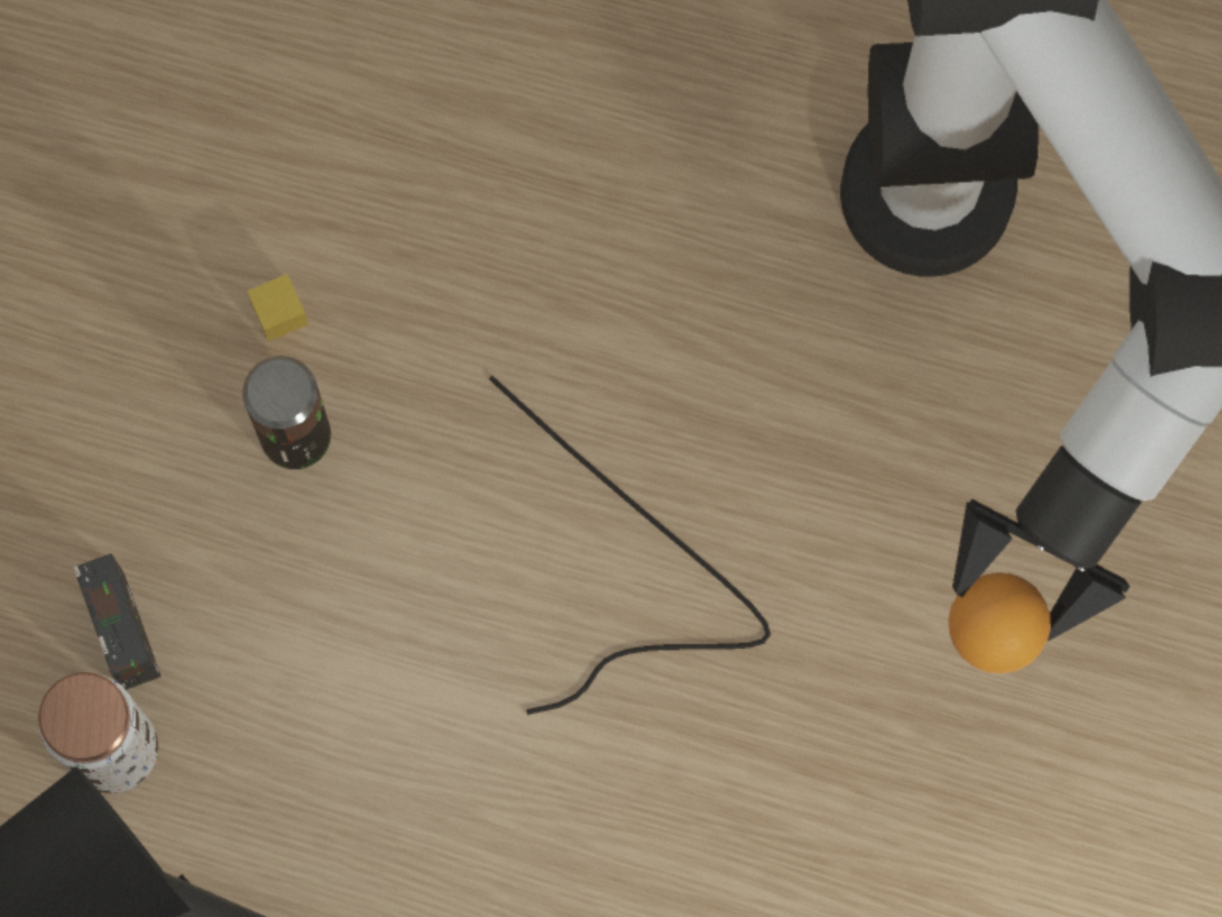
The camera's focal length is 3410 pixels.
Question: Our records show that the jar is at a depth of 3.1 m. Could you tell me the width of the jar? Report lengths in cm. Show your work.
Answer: Depth ≈ 310.0 cm (your figure)
Edges: (64, 766), (131, 699)
Size in pixels = √((131 − 64)² + (766 − 699)²) = 95 px
Physical size = depth × size in pixels ÷ focal length = 310.0 × 95 ÷ 3410 = 8.6 cm
